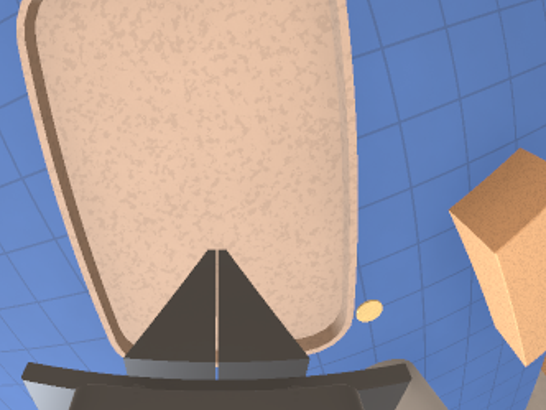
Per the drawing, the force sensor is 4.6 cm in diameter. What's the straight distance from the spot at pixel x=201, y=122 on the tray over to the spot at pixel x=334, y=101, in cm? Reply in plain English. The segment joining the spot at pixel x=201, y=122 on the tray and the spot at pixel x=334, y=101 has a length of 6.5 centimetres.
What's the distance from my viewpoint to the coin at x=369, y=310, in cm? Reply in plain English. The z-distance from the camera to the coin at x=369, y=310 is 25.2 centimetres.
